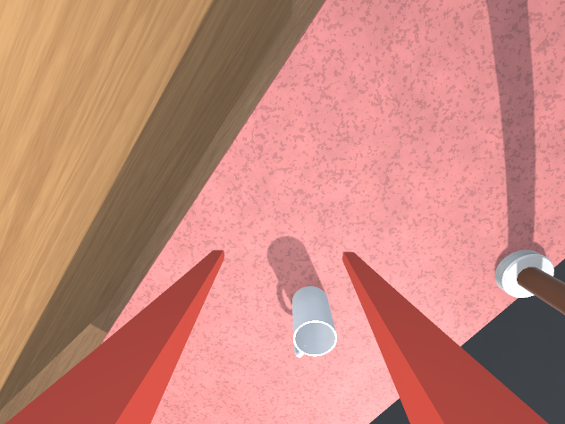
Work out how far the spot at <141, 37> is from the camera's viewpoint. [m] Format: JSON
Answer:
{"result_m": 0.422}
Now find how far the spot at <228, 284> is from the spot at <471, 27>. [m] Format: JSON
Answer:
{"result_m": 0.572}
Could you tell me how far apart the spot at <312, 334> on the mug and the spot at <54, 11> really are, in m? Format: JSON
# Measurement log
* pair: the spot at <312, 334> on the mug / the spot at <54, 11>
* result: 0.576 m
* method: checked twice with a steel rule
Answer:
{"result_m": 0.576}
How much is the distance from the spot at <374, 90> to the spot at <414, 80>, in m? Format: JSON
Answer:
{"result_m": 0.062}
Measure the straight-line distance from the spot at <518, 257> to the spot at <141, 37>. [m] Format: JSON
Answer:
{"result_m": 0.755}
